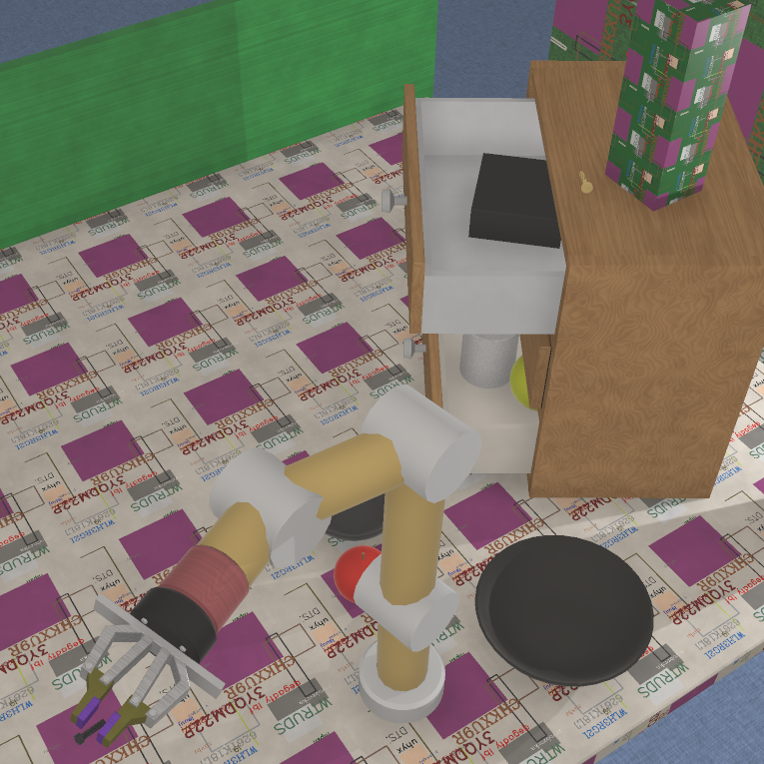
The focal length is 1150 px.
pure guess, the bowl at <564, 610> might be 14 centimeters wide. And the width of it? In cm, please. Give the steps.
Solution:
Depth: about 122.3 cm
Endpoints: (475, 611), (652, 611)
Apparent span = 652 - 475 = 177 px
Real span = depth * apparent span / focal length = 122.3 * 177 / 1150 = 18.8 cm
